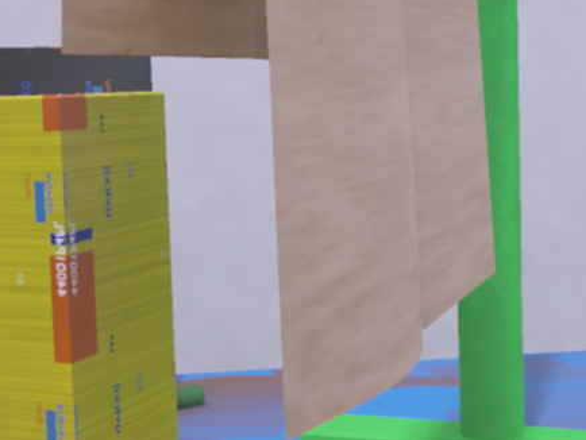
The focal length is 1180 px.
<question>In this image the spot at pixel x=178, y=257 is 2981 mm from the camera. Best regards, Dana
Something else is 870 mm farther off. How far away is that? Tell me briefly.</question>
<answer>It works out to 3851 mm.</answer>
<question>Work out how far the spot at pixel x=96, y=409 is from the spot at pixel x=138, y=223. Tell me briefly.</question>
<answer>I get 63 mm.</answer>
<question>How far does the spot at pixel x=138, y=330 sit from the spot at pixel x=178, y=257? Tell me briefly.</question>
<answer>2598 mm</answer>
